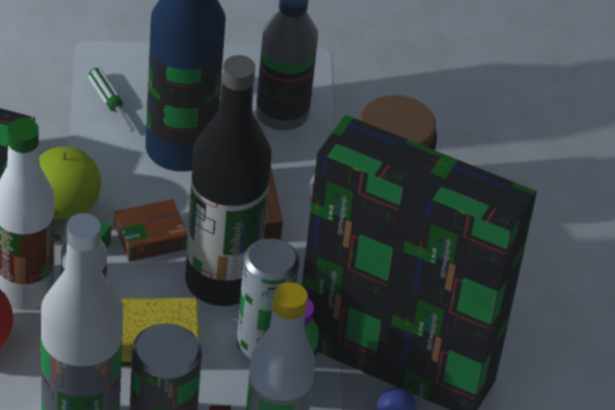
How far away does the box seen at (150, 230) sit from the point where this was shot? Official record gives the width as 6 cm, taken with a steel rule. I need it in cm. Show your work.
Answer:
Actual size = 6.0 cm (as stated)
Edge pixels: (119, 236), (183, 223)
Size in the image = √((183 − 119)² + (236 − 223)²) = 65 px
Focal length ≈ 2560 px
Depth = focal length × actual size ÷ size in the image = 2560 × 6.0 ÷ 65 = 236.3 cm
